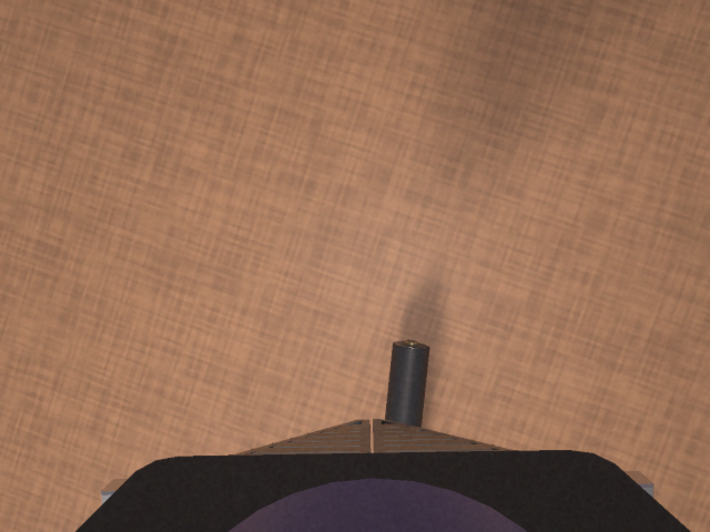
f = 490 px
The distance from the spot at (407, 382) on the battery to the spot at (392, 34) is 134 mm.
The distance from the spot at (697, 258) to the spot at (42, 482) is 280 mm.
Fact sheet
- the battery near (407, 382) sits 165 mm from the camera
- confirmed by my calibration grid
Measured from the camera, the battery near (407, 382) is 165 mm away.
